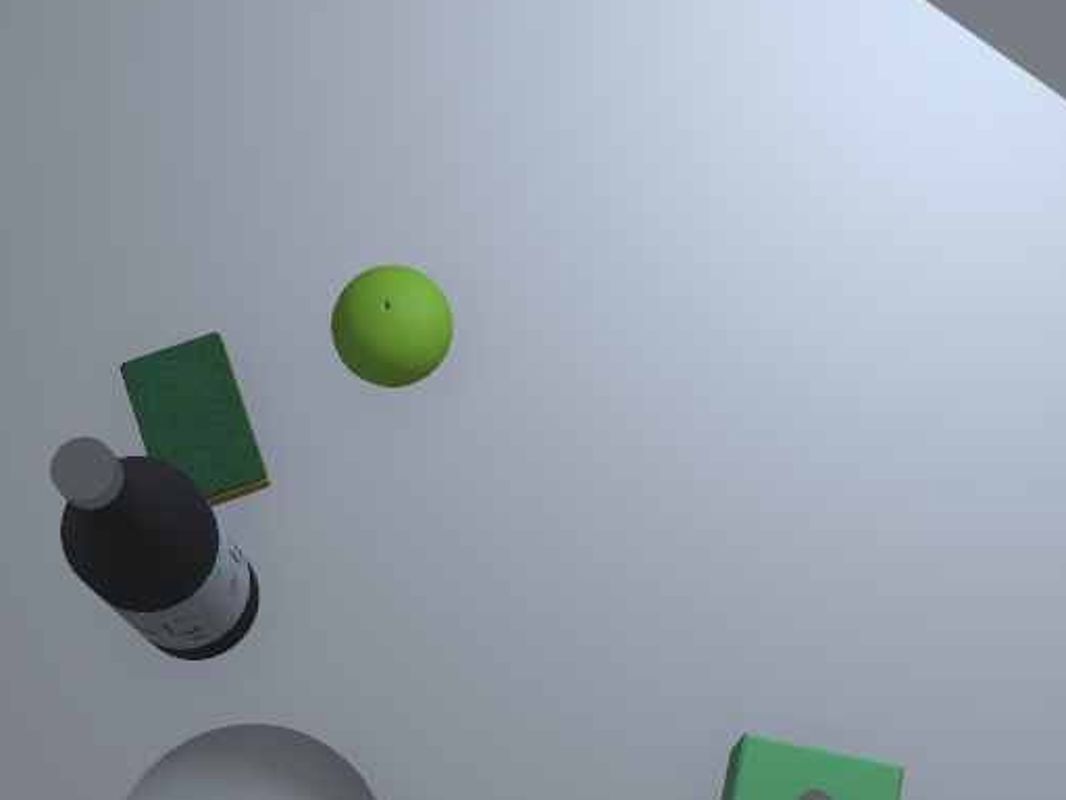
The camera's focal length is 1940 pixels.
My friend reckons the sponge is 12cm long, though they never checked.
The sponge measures 6cm across.
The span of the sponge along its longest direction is 10cm.
